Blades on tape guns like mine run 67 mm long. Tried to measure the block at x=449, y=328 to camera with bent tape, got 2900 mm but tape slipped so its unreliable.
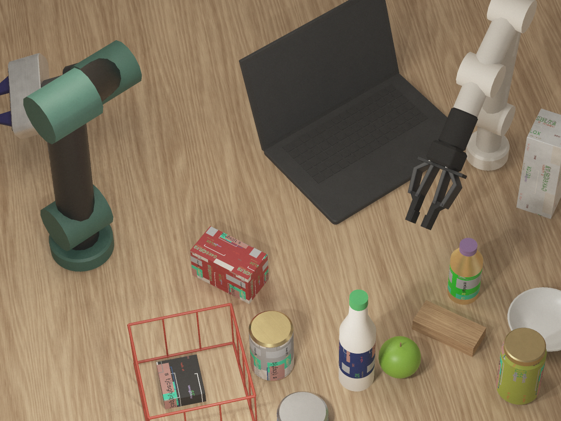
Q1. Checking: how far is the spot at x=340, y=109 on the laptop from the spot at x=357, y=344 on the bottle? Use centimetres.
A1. 64

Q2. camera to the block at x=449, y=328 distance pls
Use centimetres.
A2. 281

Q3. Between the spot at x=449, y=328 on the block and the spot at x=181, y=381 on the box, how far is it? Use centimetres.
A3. 47

